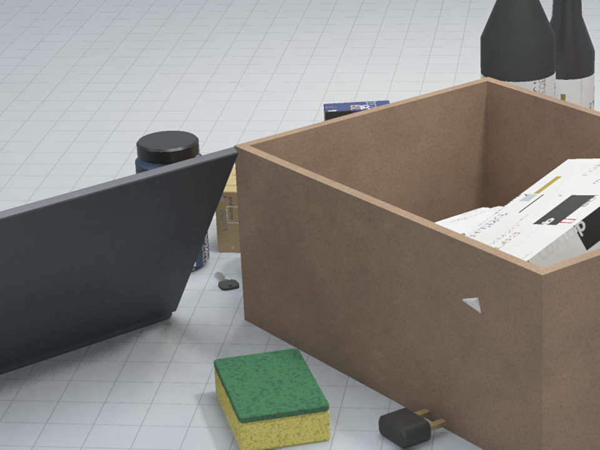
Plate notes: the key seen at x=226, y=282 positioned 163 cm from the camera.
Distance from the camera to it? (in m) 1.63 m
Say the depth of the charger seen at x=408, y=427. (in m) 1.33 m
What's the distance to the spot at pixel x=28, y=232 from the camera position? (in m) 1.35 m
